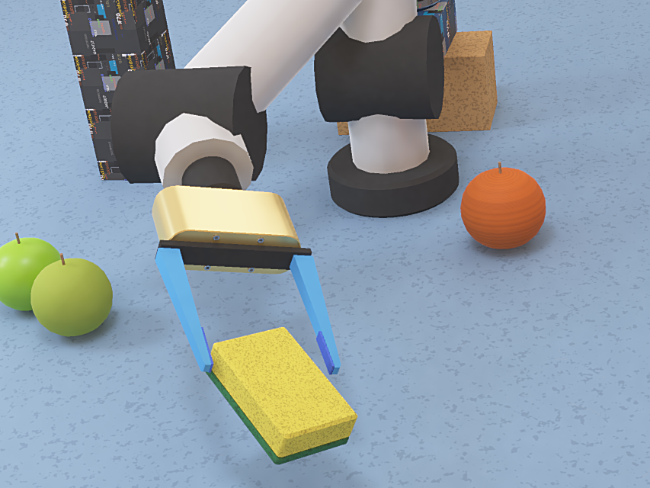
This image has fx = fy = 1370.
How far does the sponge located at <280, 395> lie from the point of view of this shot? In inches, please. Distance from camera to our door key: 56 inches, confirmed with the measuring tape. 34.5
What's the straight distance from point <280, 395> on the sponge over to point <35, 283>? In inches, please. 13.2
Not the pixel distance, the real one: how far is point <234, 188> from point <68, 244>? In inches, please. 12.6
